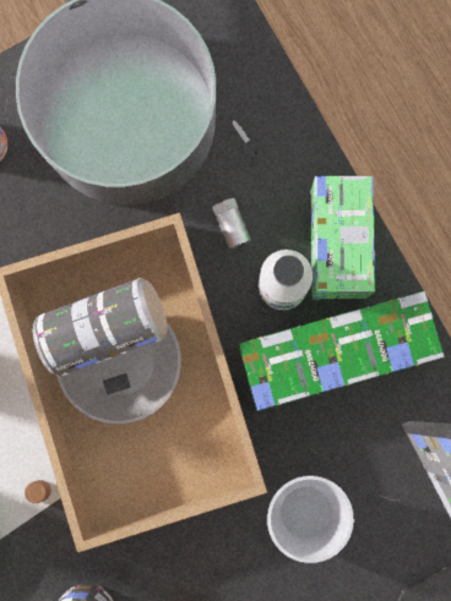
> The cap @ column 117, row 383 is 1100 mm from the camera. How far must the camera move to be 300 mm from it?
800 mm.
